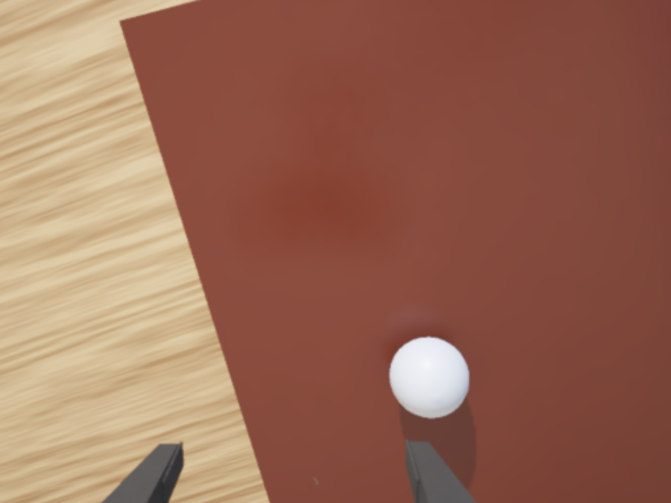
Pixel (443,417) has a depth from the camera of 296 millimeters.
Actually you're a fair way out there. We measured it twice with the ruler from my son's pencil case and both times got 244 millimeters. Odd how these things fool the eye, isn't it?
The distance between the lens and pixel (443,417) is 244 millimeters.
